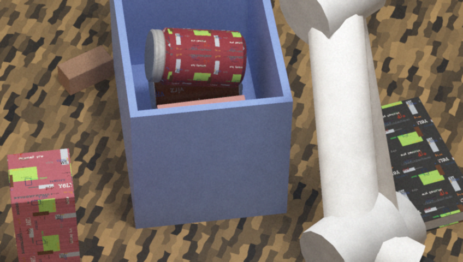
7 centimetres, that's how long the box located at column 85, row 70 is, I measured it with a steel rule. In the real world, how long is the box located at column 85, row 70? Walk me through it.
True size = 7.0 cm (from the question)
No estimate is needed, so the answer is 7.0 cm.
